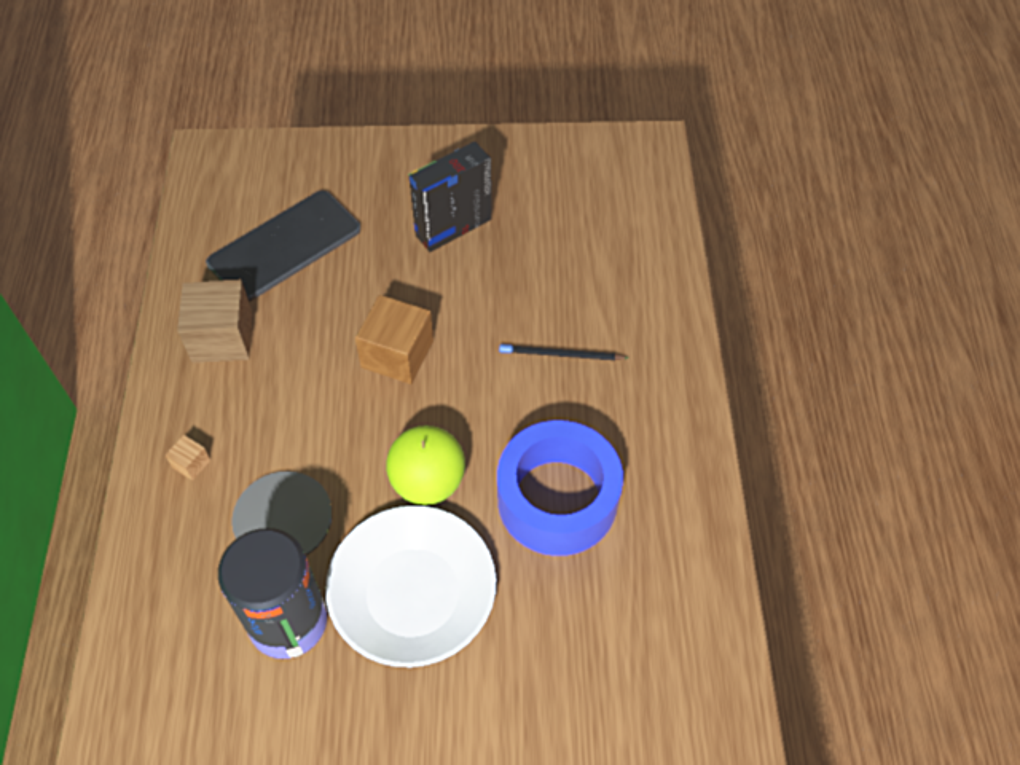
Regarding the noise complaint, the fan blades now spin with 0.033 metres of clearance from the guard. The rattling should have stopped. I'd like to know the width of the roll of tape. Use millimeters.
105 mm
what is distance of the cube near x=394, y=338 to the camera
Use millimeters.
998 mm
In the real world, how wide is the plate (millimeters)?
140 mm
